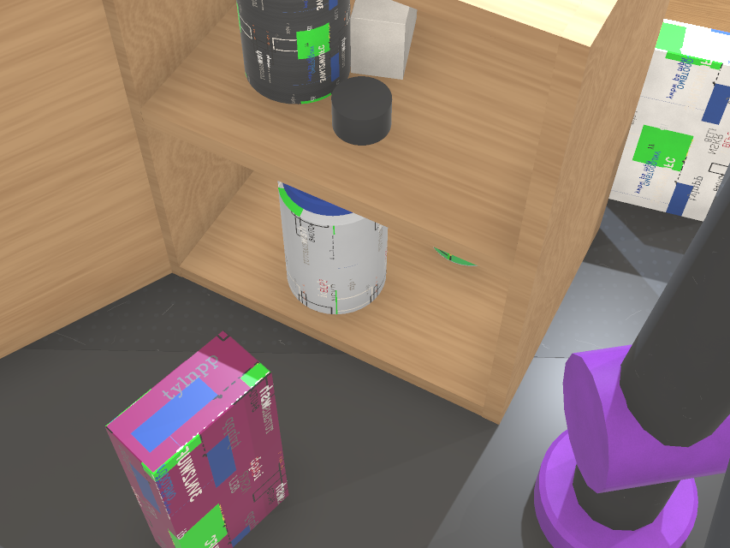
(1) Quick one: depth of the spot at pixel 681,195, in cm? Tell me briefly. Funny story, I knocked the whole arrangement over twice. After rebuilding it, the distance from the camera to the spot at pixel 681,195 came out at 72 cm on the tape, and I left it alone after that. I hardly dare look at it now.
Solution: That's 72 centimetres.
